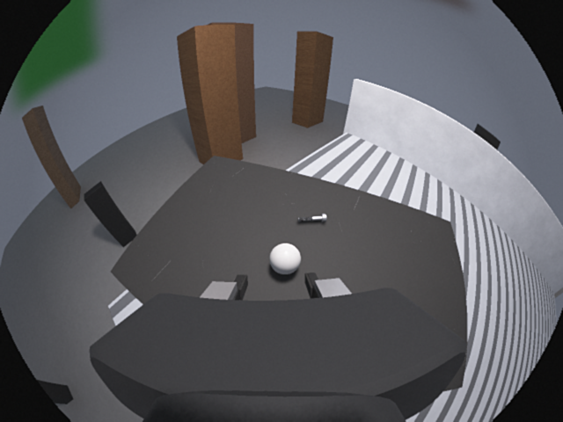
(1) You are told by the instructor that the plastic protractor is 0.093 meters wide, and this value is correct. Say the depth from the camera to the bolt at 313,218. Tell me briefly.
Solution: Maybe 0.313 meters.
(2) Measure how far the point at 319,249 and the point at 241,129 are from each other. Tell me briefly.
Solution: Close to 2.103 meters.
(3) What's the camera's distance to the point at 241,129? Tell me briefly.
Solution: Estimated at 2.035 meters.
